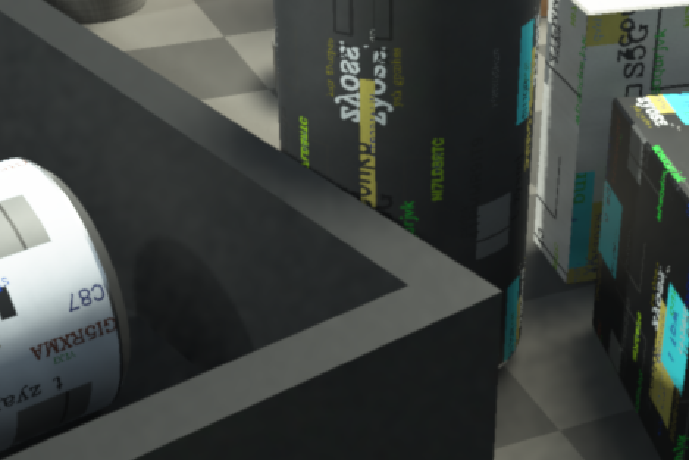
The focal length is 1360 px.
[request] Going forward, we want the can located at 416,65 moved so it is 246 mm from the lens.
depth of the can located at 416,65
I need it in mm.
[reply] I'd estimate 312 mm.
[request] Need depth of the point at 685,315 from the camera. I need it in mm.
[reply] Estimated at 313 mm.
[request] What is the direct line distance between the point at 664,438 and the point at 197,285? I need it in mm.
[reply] 126 mm or so.
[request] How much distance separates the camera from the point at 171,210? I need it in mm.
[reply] It's 356 mm away.
